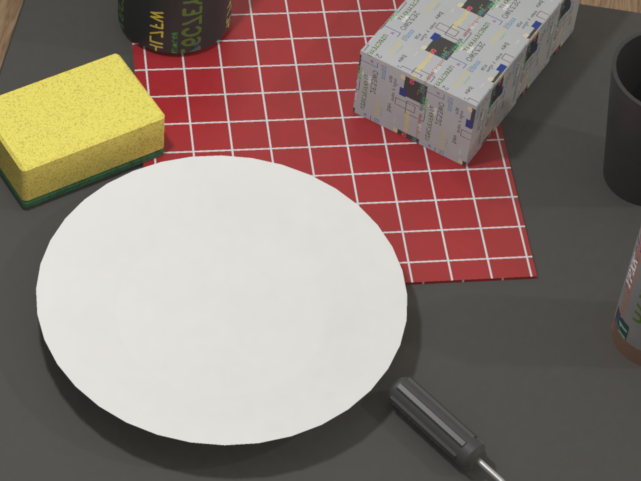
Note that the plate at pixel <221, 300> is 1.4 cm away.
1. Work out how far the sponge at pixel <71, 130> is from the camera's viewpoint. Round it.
About 1.4 m.
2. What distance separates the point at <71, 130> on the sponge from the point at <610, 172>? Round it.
About 0.4 m.
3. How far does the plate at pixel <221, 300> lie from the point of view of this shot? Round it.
I think there's been a mix-up: it looks like 1.4 m, not 1.4 cm.
